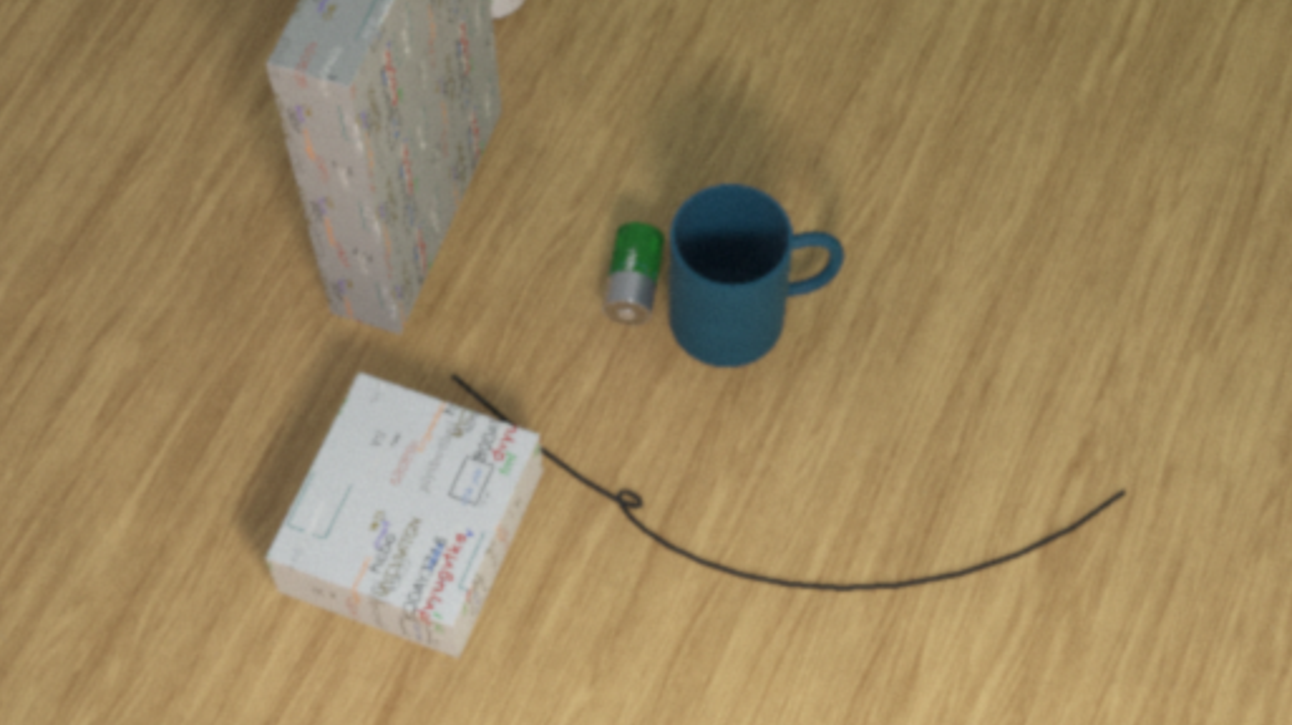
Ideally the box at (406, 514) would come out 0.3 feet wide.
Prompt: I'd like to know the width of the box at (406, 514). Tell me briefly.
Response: About 0.4 feet across.

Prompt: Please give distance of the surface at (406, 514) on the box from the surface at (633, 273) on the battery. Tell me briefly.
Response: Around 0.8 feet.

